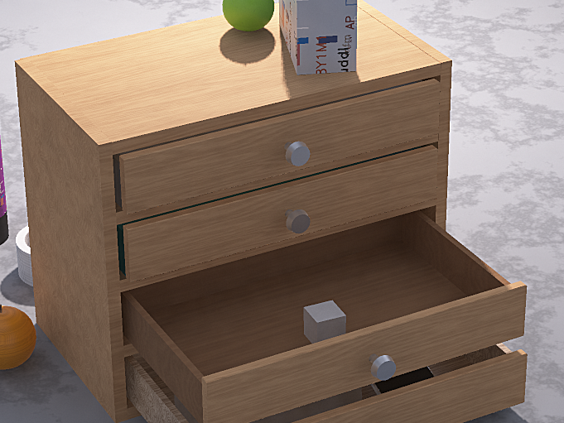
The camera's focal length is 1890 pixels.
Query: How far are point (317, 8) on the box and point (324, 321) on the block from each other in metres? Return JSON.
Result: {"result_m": 0.35}
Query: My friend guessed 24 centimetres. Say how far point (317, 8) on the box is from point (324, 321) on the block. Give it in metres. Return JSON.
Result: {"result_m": 0.35}
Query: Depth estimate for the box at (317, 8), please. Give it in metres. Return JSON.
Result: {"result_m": 2.09}
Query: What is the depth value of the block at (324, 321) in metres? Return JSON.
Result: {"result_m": 2.08}
